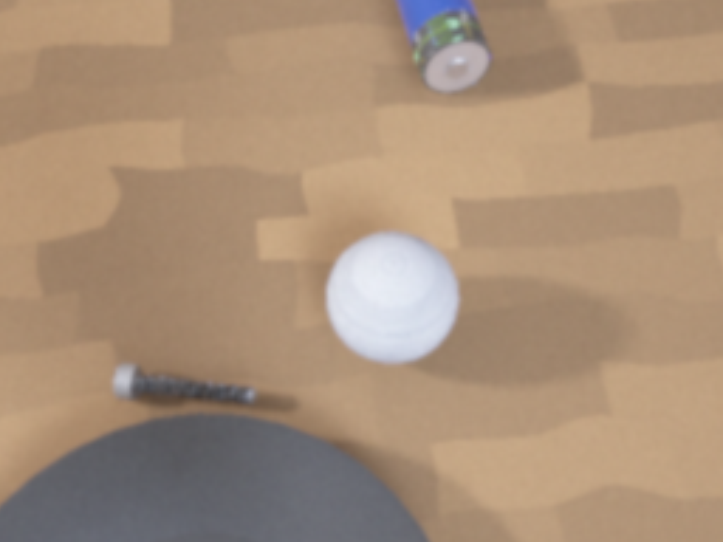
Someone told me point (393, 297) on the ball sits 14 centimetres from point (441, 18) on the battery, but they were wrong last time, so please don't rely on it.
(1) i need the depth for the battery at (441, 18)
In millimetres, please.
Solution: Maybe 307mm.
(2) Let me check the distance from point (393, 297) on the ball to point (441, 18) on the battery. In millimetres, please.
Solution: Looks like 122mm.
